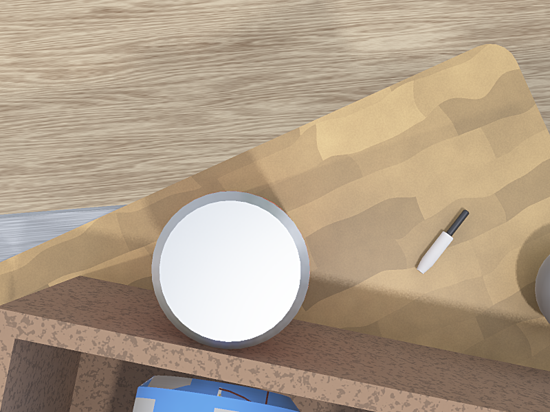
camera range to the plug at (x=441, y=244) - 15.2 inches
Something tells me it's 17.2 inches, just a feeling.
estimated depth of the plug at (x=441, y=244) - 15.2 inches
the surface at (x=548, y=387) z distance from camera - 13.5 inches
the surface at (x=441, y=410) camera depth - 10.8 inches
